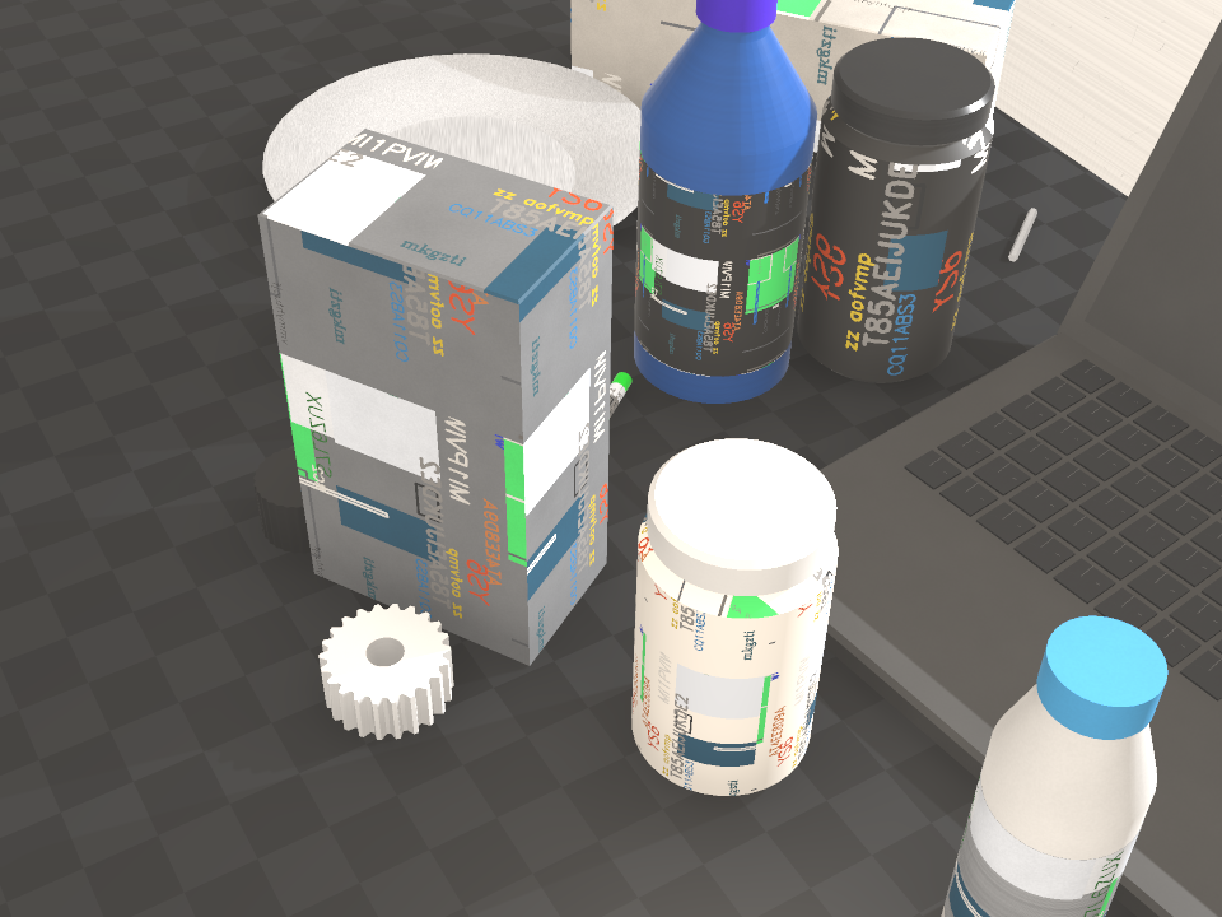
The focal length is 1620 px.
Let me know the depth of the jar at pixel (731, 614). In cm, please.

47.6 cm

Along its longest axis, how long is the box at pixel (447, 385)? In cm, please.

16.7 cm

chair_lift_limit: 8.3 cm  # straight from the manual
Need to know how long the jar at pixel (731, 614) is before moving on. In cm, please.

12 cm

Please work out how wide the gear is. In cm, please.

4.4 cm

